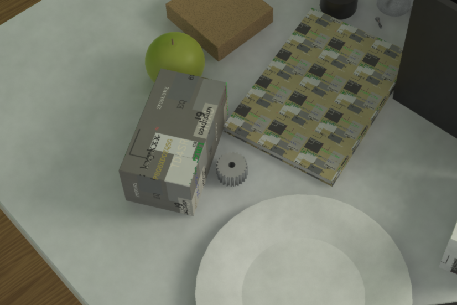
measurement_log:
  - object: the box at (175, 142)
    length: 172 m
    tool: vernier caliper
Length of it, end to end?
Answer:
Roughly 172mm. The 172 m figure must have the wrong number or unit.
